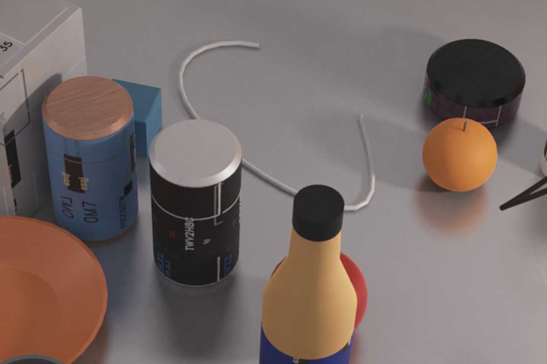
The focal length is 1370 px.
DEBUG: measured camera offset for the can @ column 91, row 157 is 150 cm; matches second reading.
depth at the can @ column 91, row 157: 150 cm.
